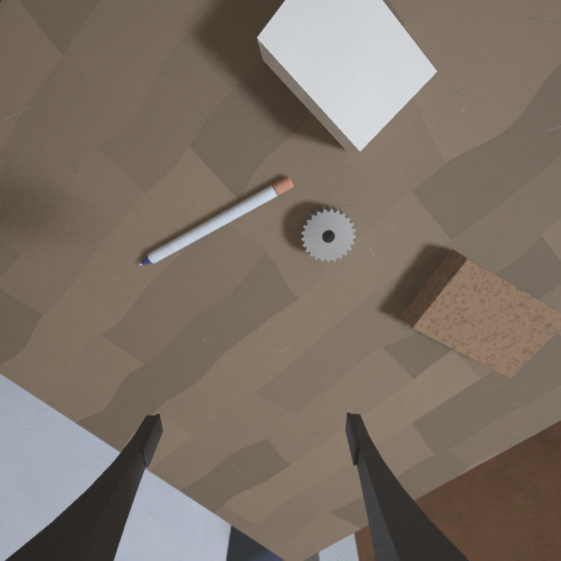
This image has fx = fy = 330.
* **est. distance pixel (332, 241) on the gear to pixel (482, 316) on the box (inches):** 5.6
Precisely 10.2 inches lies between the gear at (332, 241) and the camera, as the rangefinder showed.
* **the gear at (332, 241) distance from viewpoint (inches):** 10.2
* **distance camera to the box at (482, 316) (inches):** 10.7
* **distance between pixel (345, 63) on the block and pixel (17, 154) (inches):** 10
